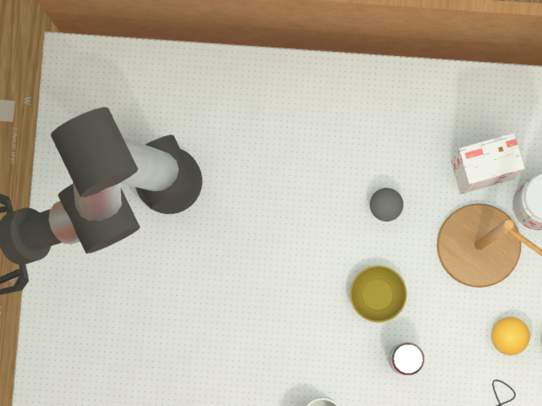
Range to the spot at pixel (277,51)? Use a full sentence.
The scene depth at the spot at pixel (277,51) is 287 centimetres.
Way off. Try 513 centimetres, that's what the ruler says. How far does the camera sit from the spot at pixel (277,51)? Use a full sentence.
The camera sees the spot at pixel (277,51) at a depth of 513 centimetres.
